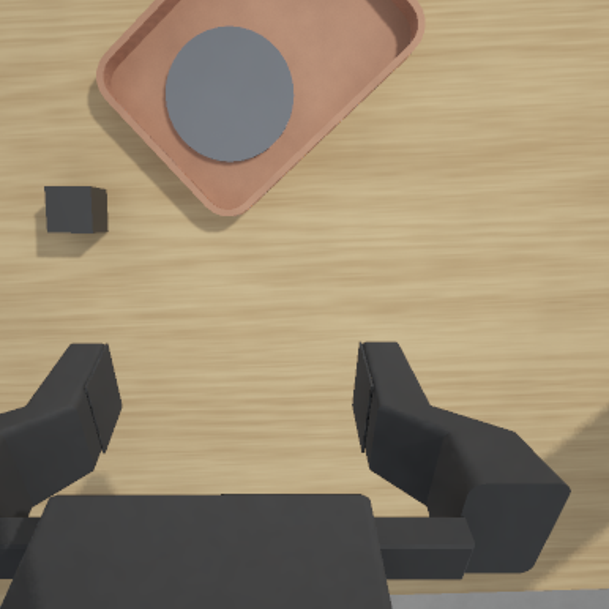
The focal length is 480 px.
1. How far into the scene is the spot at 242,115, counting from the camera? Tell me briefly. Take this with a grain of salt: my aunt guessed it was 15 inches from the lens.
12 inches from the camera.
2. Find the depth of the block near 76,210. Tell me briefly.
The depth is 12 inches.
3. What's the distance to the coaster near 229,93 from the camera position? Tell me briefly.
It's 12 inches away.
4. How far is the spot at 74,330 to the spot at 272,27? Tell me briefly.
Close to 10 inches.
